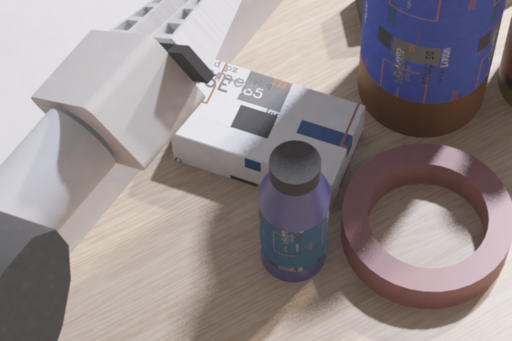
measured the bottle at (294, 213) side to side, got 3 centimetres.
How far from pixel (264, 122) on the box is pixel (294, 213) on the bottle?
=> approx. 8 centimetres
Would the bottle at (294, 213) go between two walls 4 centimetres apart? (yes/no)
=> yes
